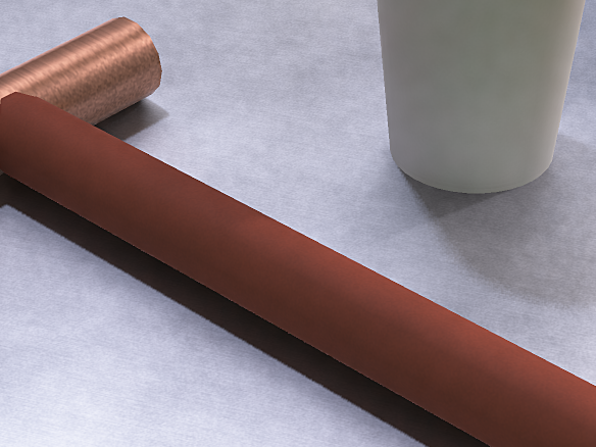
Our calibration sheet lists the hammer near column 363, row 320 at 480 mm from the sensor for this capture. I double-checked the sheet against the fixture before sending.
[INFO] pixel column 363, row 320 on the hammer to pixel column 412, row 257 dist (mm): 64
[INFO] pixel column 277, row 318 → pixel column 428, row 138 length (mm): 89
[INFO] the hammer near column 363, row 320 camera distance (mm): 480
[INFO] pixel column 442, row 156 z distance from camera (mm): 561
